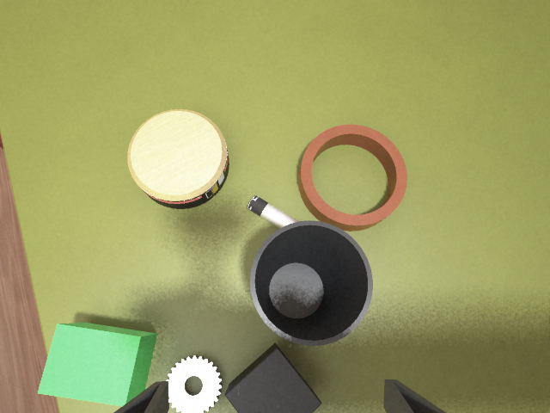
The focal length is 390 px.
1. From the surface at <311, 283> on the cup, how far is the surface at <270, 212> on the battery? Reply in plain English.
Around 2.8 inches, point to point.
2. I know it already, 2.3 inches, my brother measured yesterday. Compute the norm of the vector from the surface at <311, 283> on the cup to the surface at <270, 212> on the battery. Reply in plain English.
Straight line: 2.3 inches.
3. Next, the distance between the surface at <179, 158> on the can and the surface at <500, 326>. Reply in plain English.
It comes to 10.1 inches.
